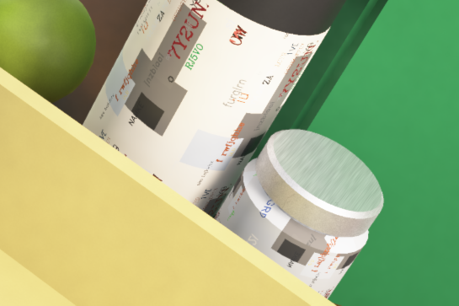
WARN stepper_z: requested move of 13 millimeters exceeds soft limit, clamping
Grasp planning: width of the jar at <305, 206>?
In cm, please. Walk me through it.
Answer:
Distance ~ 61.5 cm
Opposite edges: (249, 162), (365, 244)
Size in pixels = sqrt((365 - 249)**2 + (244 - 162)**2) = 142 px
Focal length ~ 1400 px
Real size = distance * size in pixels / focal length = 61.5 * 142 / 1400 = 6.2 cm
